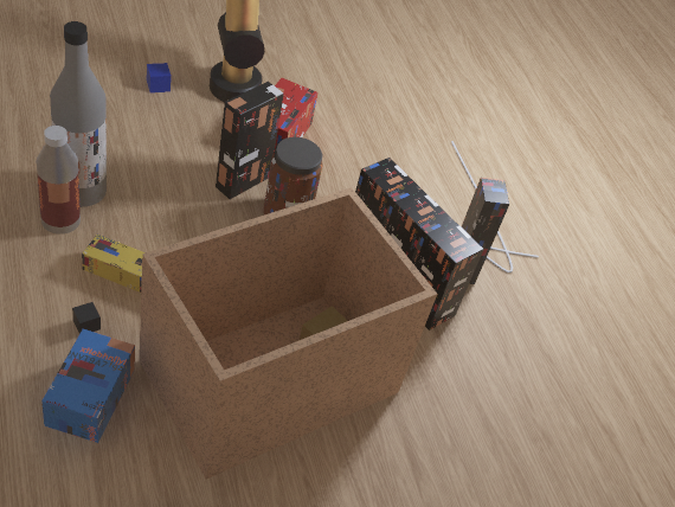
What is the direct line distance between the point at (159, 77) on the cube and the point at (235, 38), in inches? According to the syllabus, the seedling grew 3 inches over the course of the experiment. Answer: 6
